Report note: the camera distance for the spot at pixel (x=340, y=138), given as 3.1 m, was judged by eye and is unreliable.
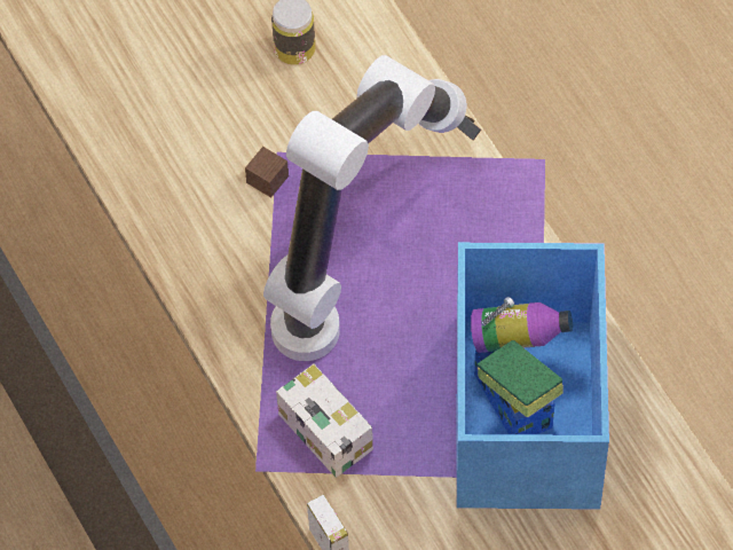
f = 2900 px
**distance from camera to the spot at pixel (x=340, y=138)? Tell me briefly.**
Roughly 3.8 m.

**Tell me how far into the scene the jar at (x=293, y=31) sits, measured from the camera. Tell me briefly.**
About 4.3 m from the camera.

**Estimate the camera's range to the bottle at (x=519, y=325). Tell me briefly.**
About 4 m from the camera.

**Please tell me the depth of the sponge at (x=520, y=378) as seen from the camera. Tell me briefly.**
4 m from the camera.

